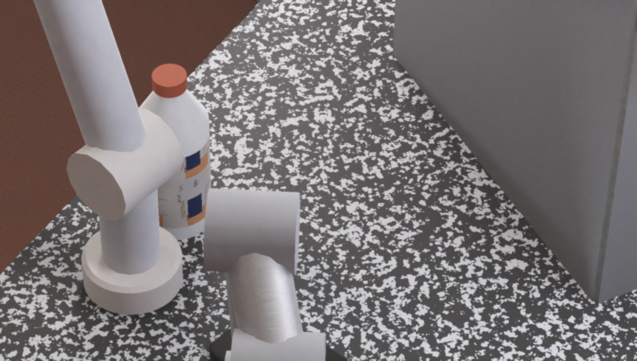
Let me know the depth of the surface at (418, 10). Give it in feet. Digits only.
6.9
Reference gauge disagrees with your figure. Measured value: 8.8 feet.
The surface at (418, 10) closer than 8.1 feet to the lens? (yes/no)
No
